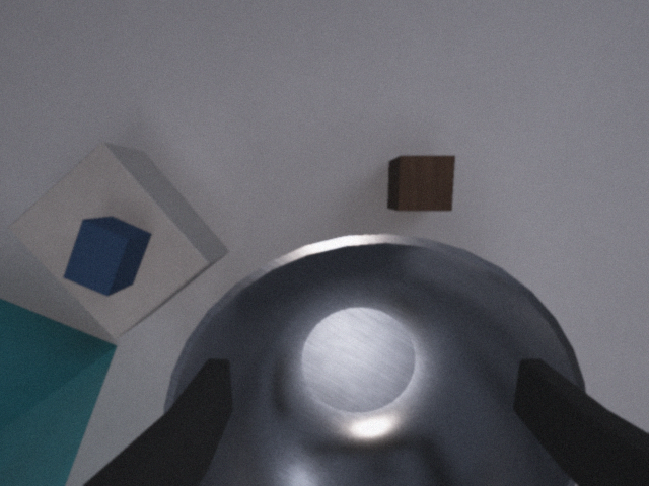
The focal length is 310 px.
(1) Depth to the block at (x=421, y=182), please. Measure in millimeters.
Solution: 144
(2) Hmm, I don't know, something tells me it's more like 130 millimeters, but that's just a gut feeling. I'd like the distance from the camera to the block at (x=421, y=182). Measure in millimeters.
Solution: 144
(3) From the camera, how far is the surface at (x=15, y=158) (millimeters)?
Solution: 168
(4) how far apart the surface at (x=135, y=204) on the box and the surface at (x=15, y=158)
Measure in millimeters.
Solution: 92
